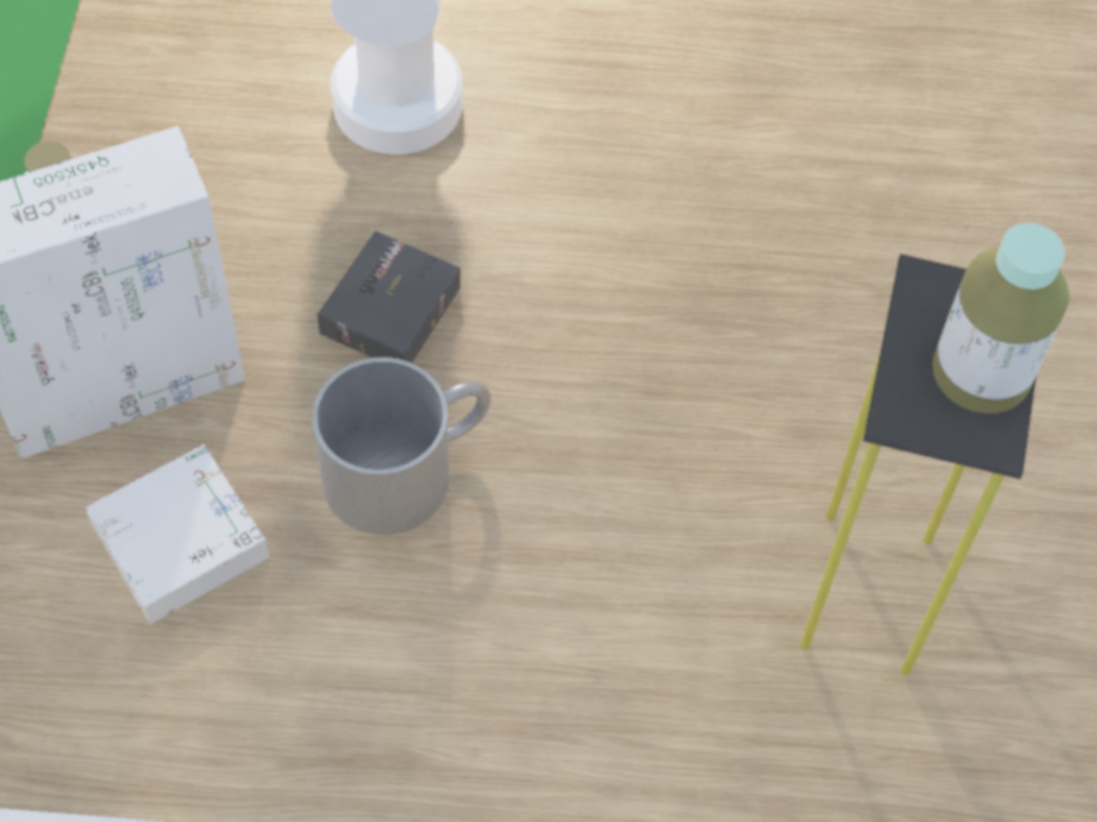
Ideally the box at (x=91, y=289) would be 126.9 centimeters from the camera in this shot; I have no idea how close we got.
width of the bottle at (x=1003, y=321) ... 5.1 centimeters.
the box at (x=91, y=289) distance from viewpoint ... 116.8 centimeters.
